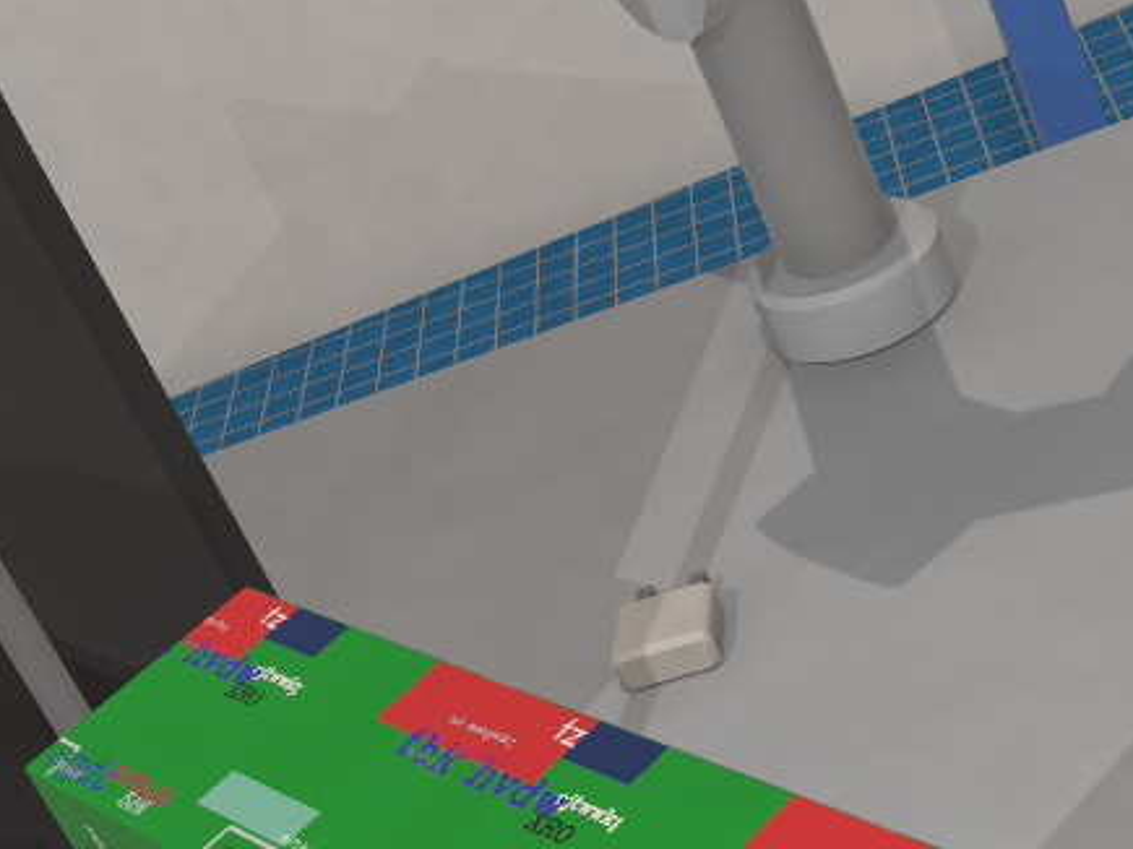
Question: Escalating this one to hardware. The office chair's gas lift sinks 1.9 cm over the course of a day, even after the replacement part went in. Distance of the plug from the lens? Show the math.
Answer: Physical span ≈ 4.2 cm
Edge pixels: (612, 647), (723, 615)
Span in pixels = √((723 − 612)² + (647 − 615)²) = 116 px
Focal length ≈ 2570 px
Distance from the camera = focal length × physical span / span in pixels = 2570 × 4.2 / 116 = 93.1 cm
